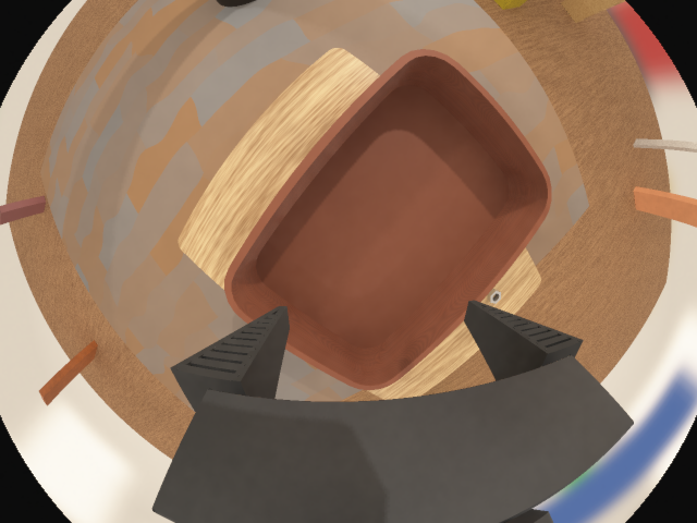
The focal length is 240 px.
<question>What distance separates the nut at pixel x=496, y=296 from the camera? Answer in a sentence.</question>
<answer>That's 10.1 inches.</answer>
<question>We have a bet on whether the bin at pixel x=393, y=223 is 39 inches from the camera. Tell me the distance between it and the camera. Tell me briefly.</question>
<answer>8.9 inches from the camera.</answer>
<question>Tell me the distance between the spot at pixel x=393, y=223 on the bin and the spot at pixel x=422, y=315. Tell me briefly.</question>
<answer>4 inches or so.</answer>
